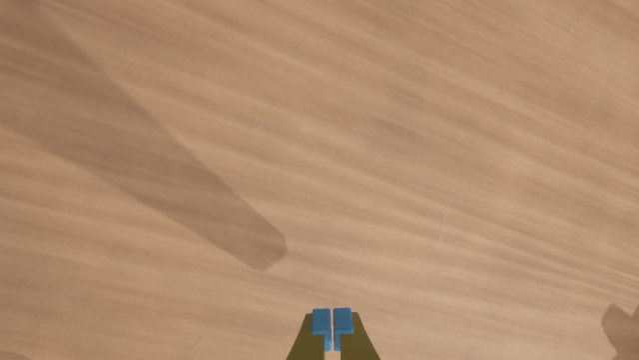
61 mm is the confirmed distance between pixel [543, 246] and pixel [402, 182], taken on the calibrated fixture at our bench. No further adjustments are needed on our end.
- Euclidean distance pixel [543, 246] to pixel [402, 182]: 61 mm
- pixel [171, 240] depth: 110 mm
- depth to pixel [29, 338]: 105 mm
